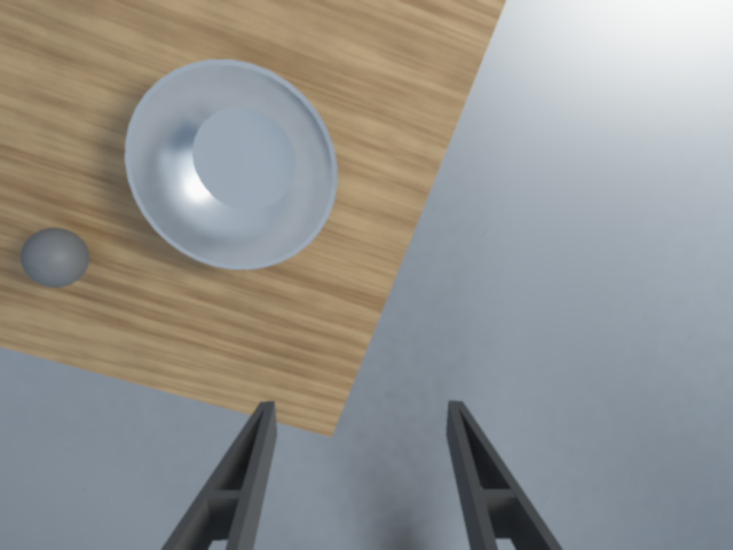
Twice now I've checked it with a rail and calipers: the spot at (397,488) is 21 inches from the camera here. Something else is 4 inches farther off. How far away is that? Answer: 25 inches
